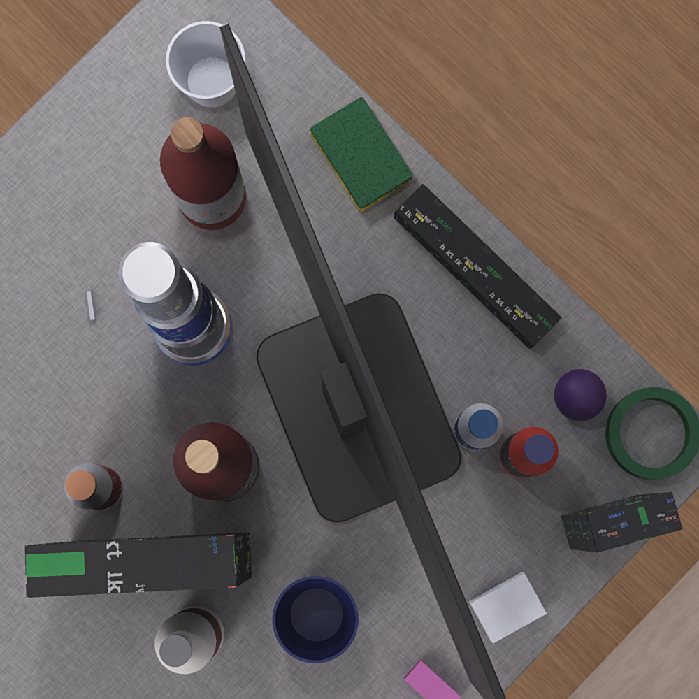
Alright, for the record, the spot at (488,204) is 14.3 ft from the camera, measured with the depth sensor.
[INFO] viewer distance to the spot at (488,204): 14.3 ft.
